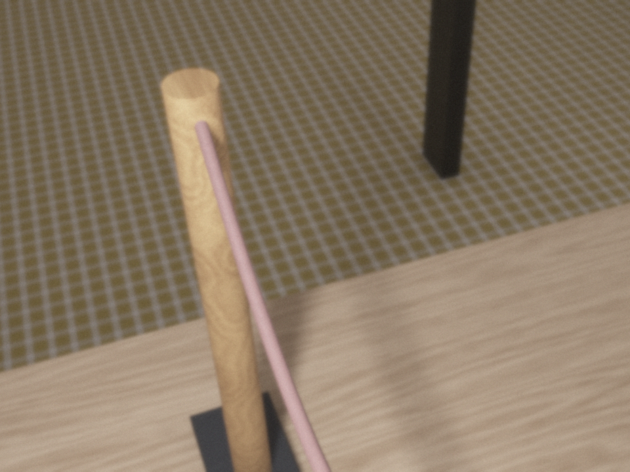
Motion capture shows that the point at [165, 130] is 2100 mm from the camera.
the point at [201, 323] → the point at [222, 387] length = 184 mm
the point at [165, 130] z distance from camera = 2100 mm
